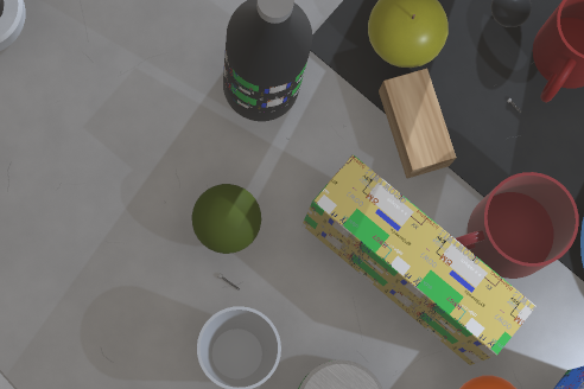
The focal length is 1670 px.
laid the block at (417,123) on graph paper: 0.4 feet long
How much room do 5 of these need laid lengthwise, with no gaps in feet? That comes to 2 feet.
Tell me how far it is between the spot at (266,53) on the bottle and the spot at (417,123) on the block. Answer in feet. I get 1 foot.
